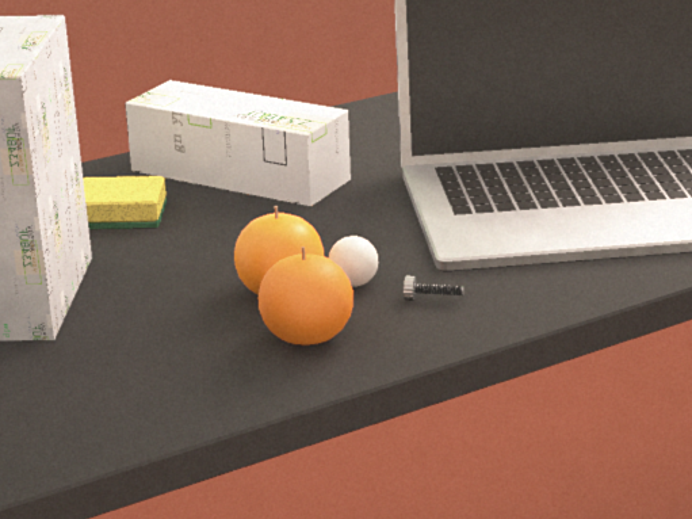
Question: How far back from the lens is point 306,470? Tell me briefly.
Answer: The distance between the lens and point 306,470 is 259 cm.

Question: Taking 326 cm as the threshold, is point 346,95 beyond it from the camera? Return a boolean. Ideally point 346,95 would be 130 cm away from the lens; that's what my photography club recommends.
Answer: True.

